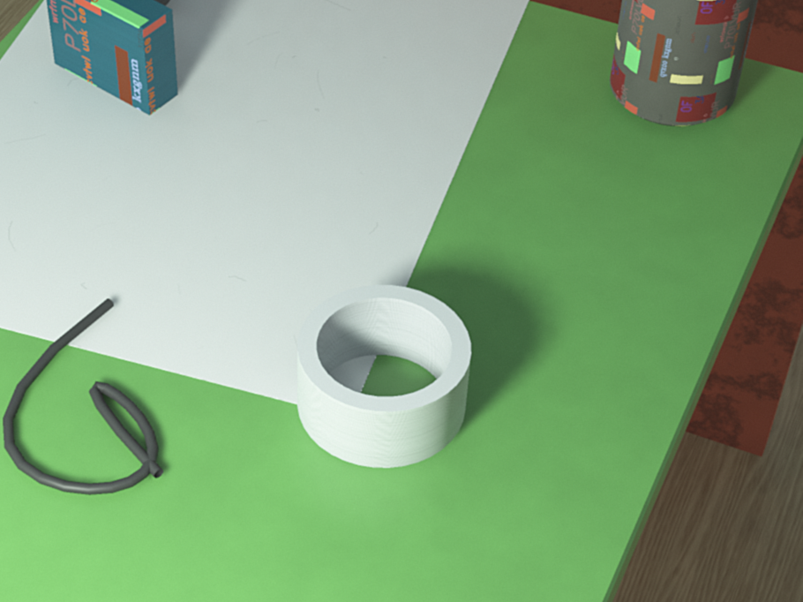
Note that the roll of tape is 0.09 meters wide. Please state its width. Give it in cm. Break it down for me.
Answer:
Actual size = 9.0 cm (your figure)
So the width is 9.0 cm.
